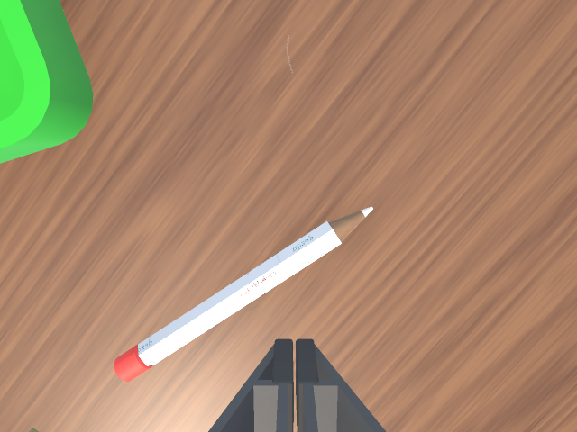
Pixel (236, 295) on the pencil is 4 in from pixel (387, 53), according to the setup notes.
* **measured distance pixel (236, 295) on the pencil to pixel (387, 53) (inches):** 4
